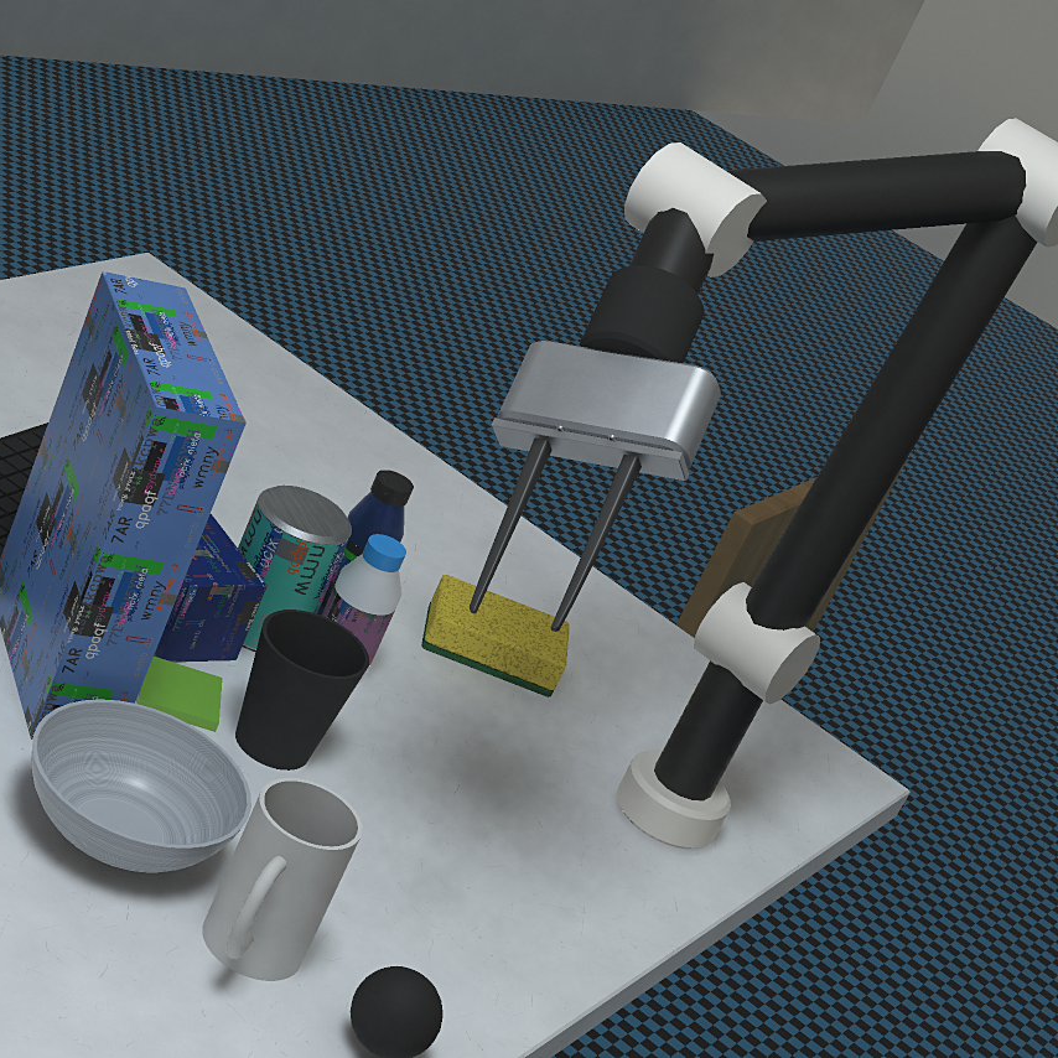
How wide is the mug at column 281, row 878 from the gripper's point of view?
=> 0.07 m.
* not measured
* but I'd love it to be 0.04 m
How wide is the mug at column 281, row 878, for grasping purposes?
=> 0.07 m.
